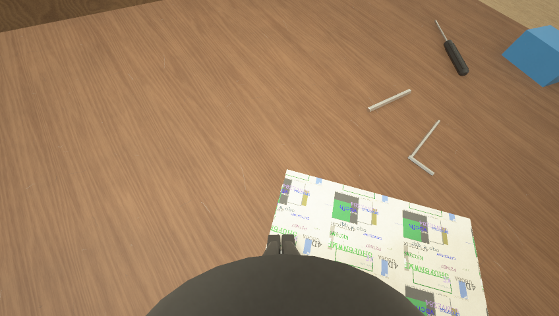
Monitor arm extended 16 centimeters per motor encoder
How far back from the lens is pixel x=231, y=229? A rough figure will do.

20 centimeters.

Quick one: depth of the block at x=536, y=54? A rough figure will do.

35 centimeters.

